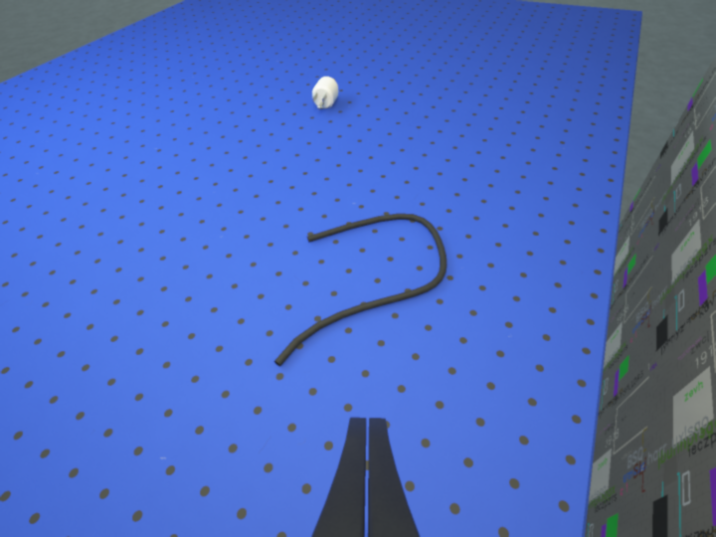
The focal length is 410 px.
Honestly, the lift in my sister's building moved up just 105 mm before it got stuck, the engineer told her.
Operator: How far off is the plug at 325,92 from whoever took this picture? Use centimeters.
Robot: 53.5cm
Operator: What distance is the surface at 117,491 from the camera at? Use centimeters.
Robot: 25.1cm
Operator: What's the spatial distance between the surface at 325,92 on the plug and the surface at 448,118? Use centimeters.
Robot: 16.2cm
